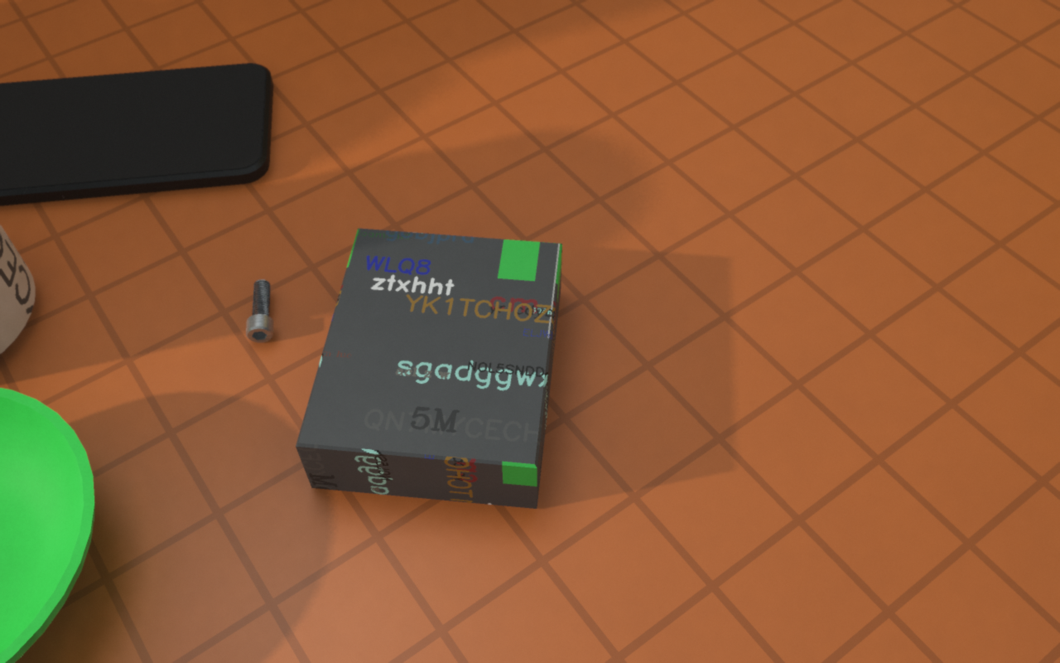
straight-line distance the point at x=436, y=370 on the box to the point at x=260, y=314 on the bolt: 8 cm
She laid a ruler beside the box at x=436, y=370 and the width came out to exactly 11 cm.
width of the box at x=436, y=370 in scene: 11 cm
